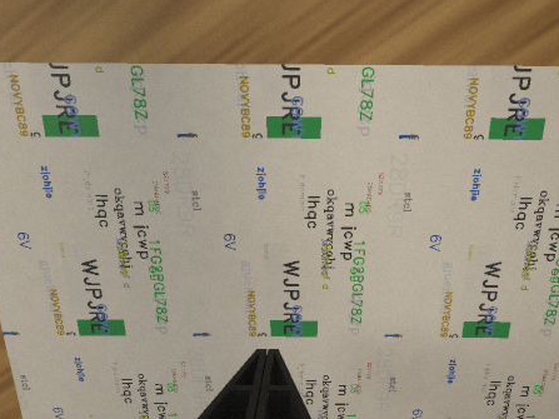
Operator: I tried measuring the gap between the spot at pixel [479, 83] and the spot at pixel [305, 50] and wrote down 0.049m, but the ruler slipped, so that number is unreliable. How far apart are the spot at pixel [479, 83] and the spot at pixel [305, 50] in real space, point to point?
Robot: 0.061m
